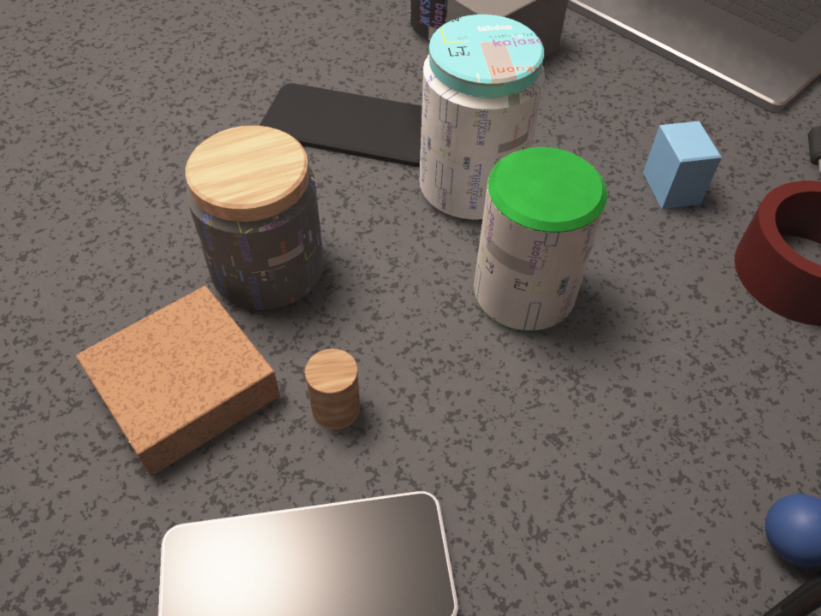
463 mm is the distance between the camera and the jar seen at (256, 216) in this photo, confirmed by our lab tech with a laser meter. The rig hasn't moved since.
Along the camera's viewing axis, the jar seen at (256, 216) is 463 mm out.
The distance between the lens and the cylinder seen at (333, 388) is 447 mm.
